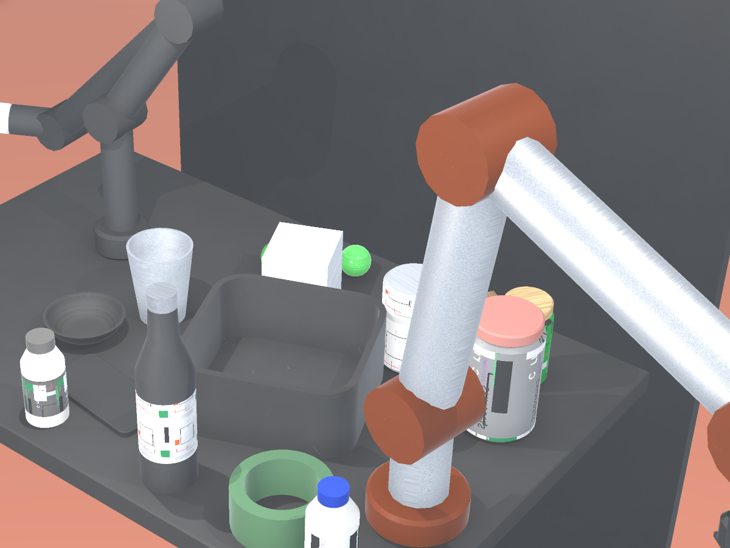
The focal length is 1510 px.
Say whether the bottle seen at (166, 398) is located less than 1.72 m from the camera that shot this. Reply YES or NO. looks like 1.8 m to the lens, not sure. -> YES
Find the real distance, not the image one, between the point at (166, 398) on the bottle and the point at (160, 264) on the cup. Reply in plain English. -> The 3D distance between the point at (166, 398) on the bottle and the point at (160, 264) on the cup comes to 0.28 m.
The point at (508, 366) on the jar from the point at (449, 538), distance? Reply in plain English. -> The distance from the point at (508, 366) on the jar to the point at (449, 538) is 0.19 m.
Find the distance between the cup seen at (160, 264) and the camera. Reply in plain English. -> In camera coordinates, the cup seen at (160, 264) has a depth of 1.73 m.
